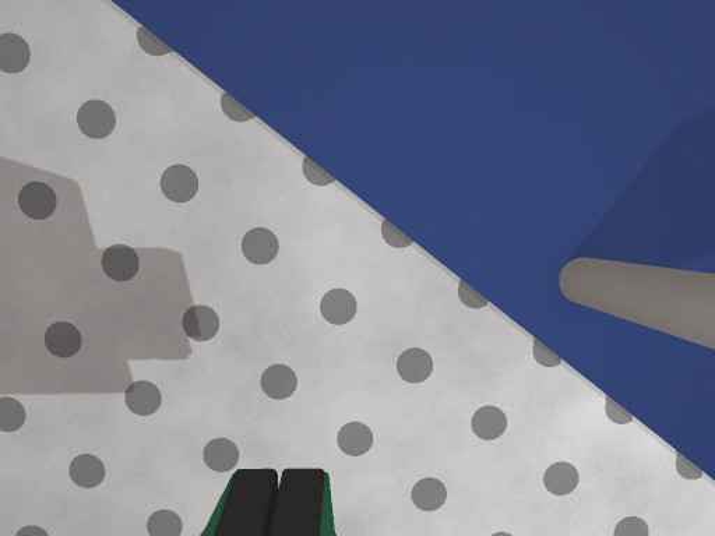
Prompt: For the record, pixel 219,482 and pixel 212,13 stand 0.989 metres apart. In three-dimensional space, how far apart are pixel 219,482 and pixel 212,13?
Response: 0.989 metres

